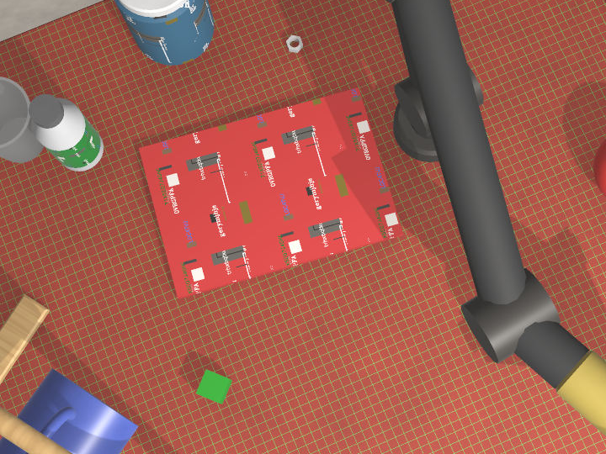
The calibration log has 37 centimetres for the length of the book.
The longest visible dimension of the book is 37 centimetres.
